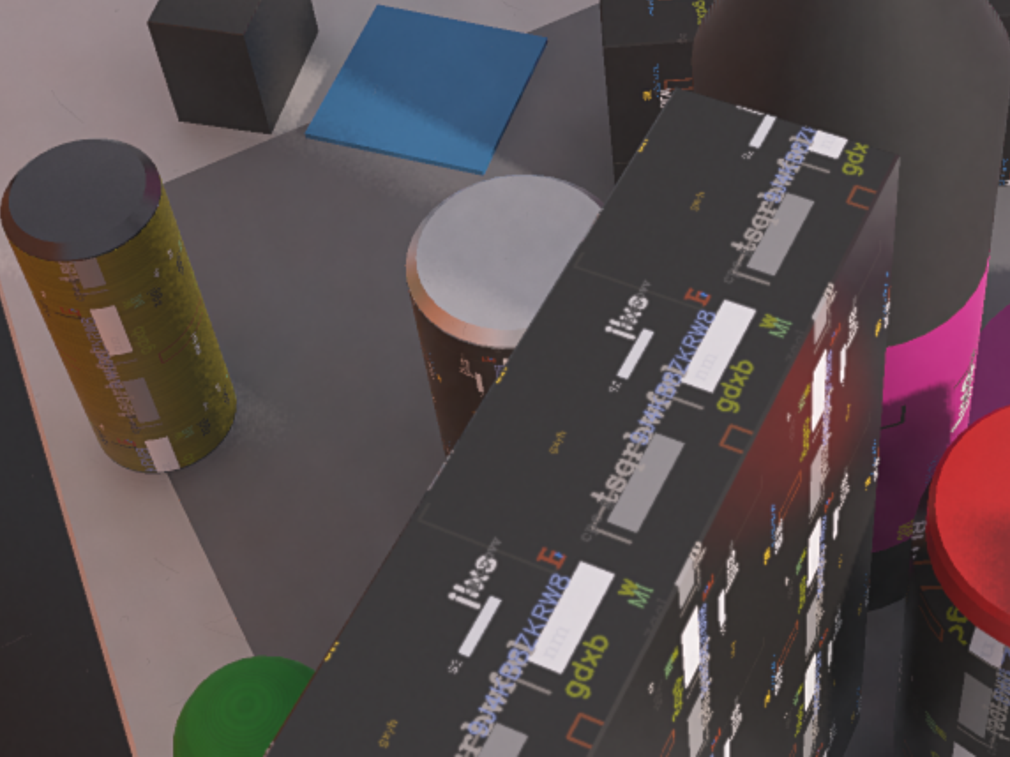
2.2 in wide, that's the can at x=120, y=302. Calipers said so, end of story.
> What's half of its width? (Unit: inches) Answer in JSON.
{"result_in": 1.1}
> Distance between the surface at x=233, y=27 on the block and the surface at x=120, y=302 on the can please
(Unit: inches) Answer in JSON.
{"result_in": 7.7}
